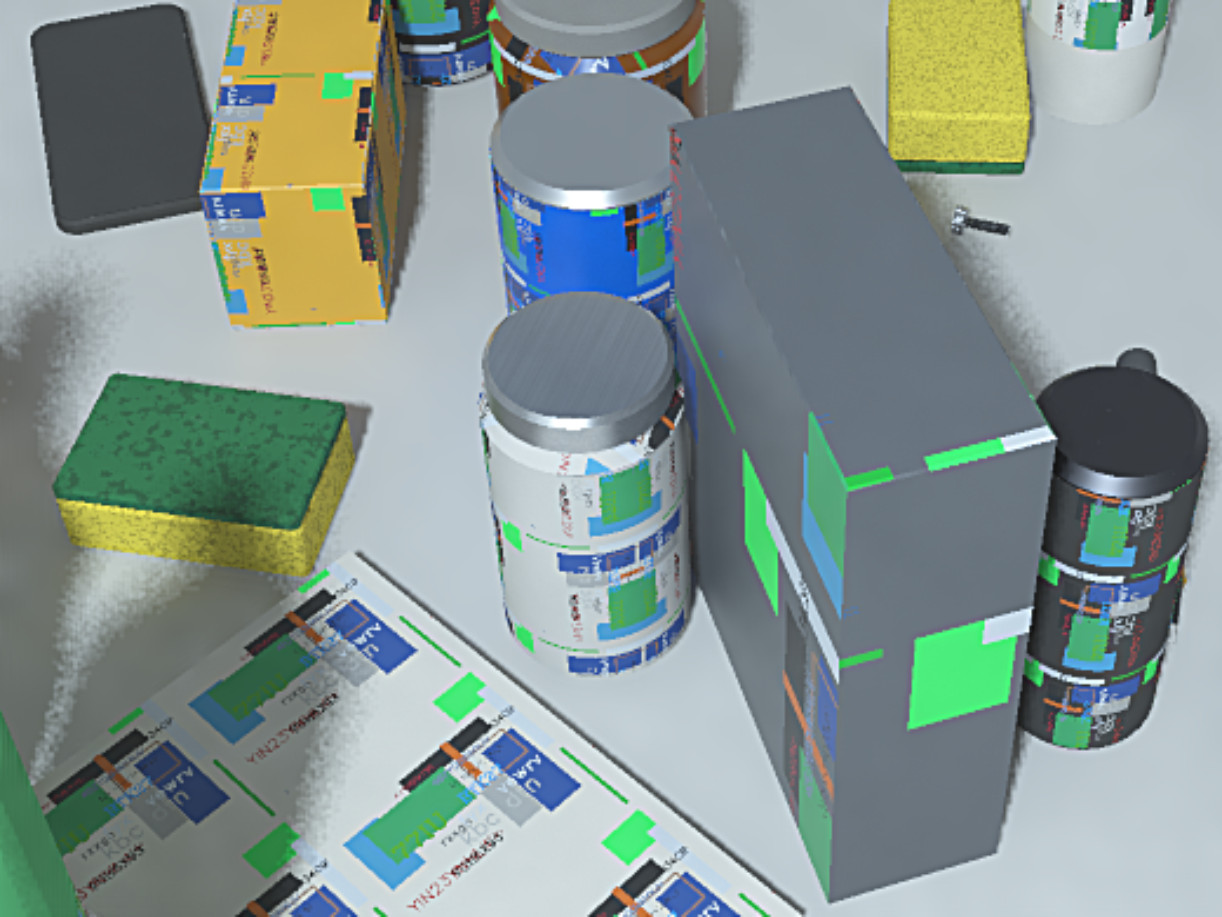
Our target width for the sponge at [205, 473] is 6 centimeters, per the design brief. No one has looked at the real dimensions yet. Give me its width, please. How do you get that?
Distance ≈ 78.7 cm
Edges: (192, 560), (214, 387)
Size in pixels = sqrt((214 - 192)^2 + (560 - 387)^2) = 174 px
Focal length ≈ 2210 px
Physical size = distance * size in pixels / focal length = 78.7 * 174 / 2210 = 6.2 cm
